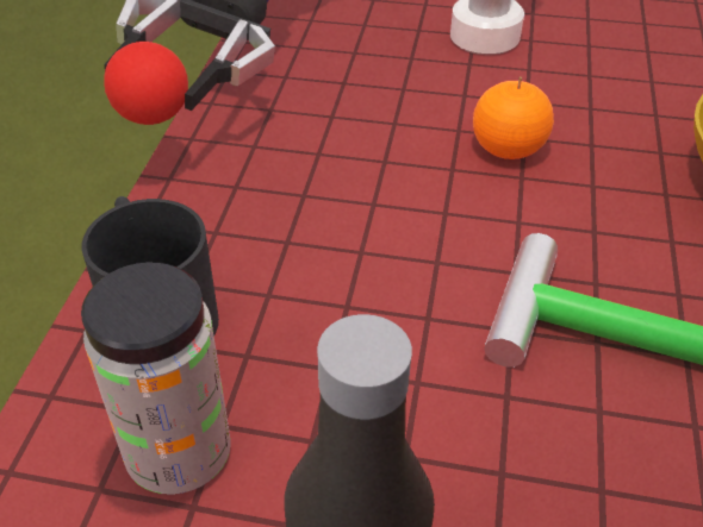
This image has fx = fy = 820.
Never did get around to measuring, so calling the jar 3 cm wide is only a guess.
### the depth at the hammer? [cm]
55 cm

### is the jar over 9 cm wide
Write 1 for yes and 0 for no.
0

